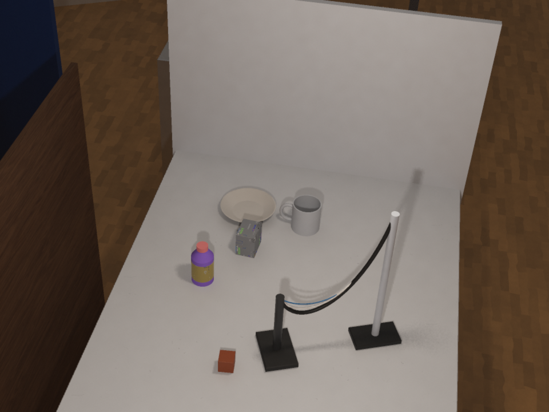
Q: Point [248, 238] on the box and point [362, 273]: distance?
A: Approx. 1.4 feet
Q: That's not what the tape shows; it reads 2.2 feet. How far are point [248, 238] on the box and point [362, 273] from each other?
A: 2.2 feet
